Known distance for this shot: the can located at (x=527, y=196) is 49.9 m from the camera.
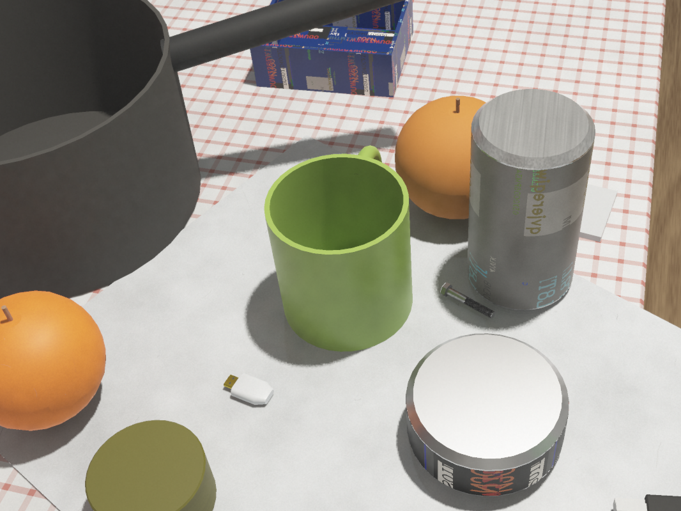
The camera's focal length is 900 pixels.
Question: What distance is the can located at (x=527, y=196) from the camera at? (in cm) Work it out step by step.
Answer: 49.9 m can't be right, so I'll go by the picture.
Physical span ≈ 6.3 cm
Endpoints: (469, 197), (584, 201)
Span in pixels = √((584 − 469)² + (201 − 197)²) = 115 px
Depth = focal length × physical span / span in pixels = 900 × 6.3 / 115 = 49.3 cm
